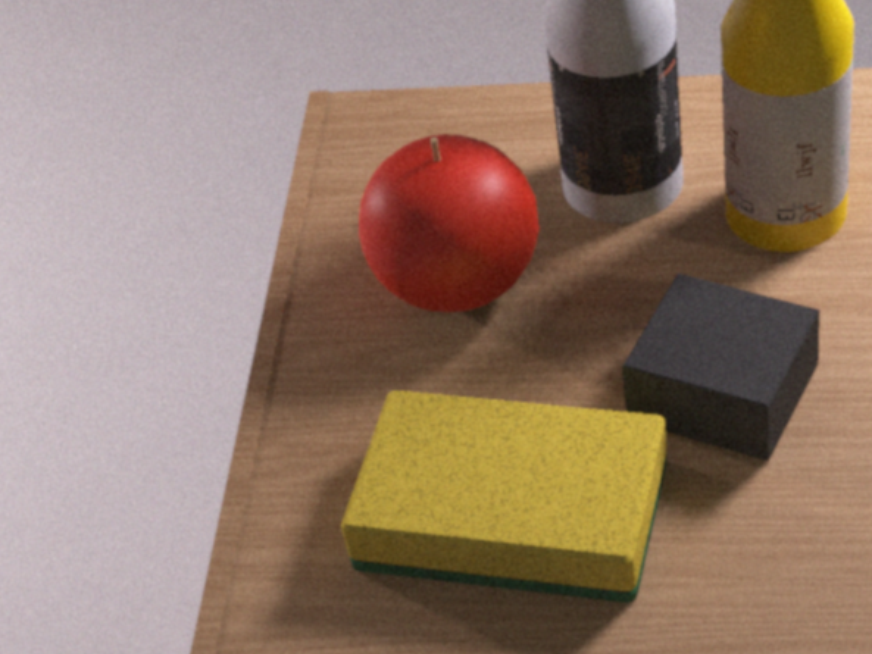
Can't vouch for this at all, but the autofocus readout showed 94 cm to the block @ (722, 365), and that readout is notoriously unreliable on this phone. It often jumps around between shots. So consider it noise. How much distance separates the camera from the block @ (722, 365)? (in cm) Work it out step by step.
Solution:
Real span: about 6.3 cm
Opposite edges: (639, 340), (804, 388)
Span in the image = sqrt((804 - 639)^2 + (388 - 340)^2) = 172 px
Focal length: about 1890 px
Depth = focal length * real span / span in the image = 1890 * 6.3 / 172 = 69.2 cm
